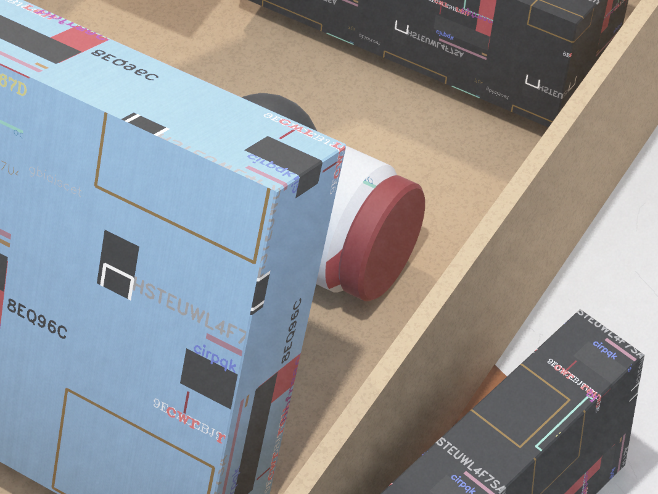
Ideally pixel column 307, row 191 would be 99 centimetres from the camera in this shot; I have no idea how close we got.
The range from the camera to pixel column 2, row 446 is 88.8 centimetres.
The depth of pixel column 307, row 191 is 77.5 centimetres.
